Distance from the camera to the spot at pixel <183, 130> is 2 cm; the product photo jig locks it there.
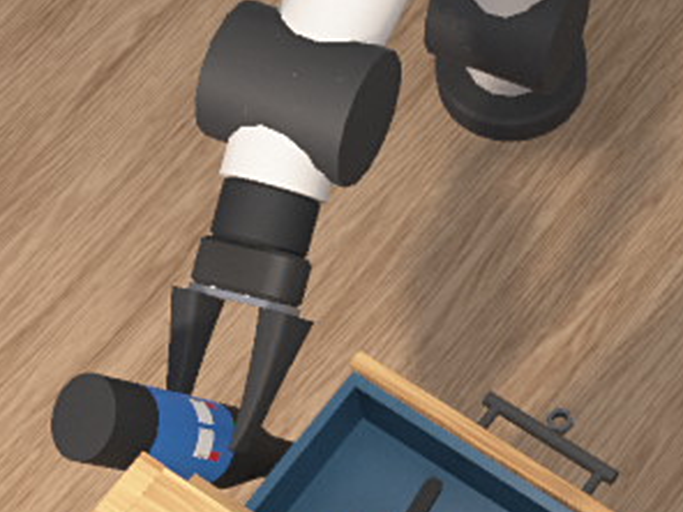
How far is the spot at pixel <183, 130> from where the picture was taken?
That 2 cm doesn't fit this picture. I'd estimate 2.01m.
